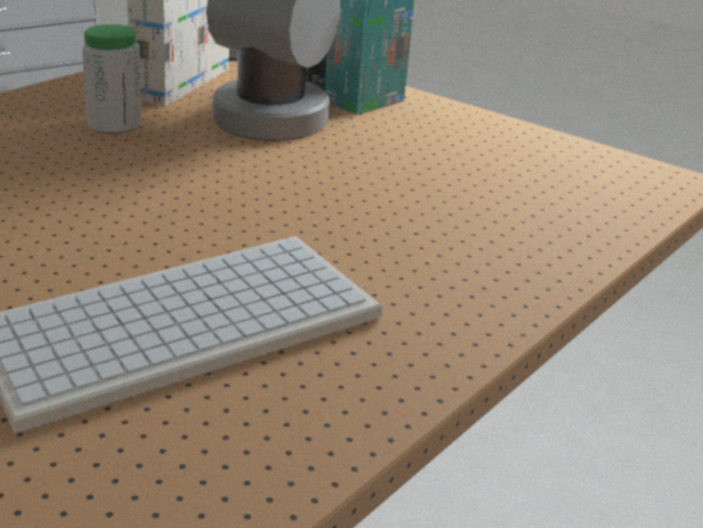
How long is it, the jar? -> 5 in
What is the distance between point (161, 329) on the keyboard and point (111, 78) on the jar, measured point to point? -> 16.9 in
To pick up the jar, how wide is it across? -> 2.5 in
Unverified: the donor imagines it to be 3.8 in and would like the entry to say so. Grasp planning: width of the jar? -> 2.5 in
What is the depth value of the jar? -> 41.2 in
